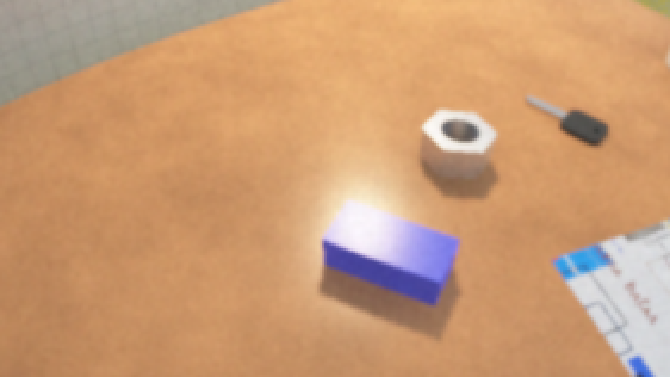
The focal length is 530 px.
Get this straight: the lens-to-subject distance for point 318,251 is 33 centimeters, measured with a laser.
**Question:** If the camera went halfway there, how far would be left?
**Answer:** 16.5 centimeters

